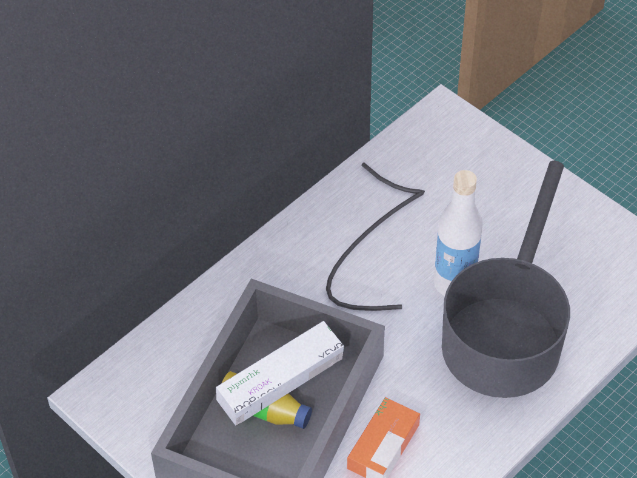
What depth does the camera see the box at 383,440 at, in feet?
6.6 ft

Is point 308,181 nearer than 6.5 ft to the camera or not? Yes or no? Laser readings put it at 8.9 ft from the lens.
no

